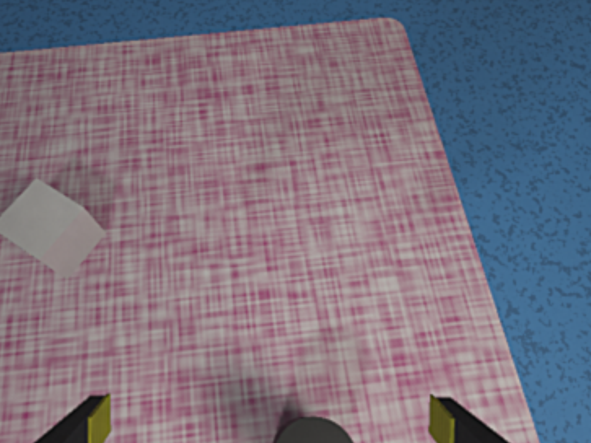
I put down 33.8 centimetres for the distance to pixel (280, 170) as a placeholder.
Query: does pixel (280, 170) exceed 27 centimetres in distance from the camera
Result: Yes.
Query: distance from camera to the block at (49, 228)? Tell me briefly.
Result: Estimated at 27.5 centimetres.
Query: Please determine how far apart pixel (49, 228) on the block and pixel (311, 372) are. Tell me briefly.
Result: About 19.5 centimetres apart.
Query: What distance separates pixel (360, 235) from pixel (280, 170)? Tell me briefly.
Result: I'd say 8.1 centimetres.
